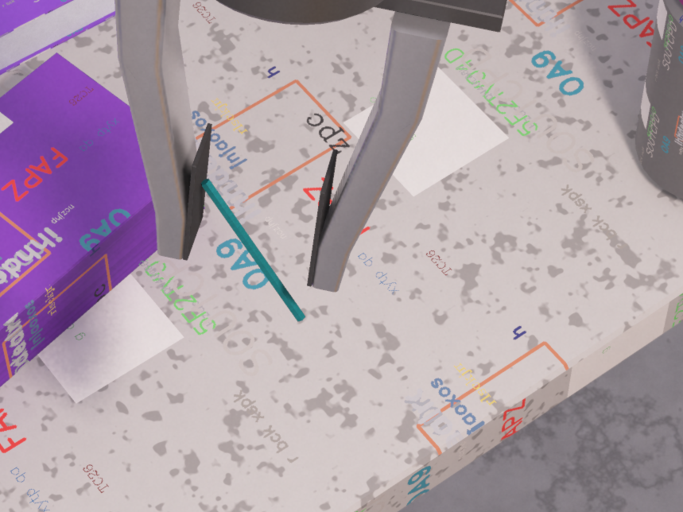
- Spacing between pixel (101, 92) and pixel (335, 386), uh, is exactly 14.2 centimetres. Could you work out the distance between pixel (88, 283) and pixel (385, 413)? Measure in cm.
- 11.6 centimetres
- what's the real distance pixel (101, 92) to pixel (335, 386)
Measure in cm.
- 14.2 centimetres
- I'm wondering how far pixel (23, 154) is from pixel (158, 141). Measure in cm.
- 24 centimetres
